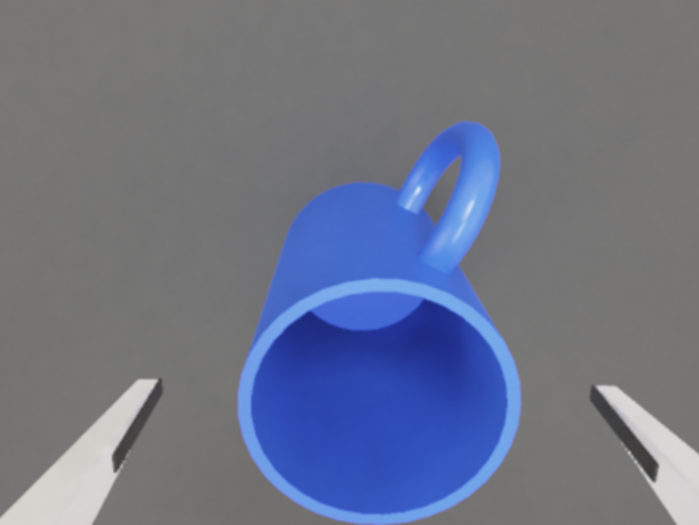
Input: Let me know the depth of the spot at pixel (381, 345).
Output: That's 23.2 centimeters.
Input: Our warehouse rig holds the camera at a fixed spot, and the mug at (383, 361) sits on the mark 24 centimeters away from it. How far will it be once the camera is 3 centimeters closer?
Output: That comes to 21 centimeters.
